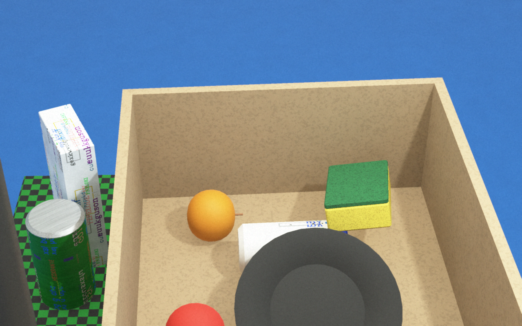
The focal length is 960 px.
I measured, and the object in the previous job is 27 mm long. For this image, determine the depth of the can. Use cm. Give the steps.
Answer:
True size ~ 13.3 cm
Opposite edges: (51, 199), (70, 309)
Apparent size = sqrt((70 - 51)**2 + (309 - 199)**2) = 112 px
Depth = focal length * true size / apparent size = 960 * 13.3 / 112 = 114.0 cm
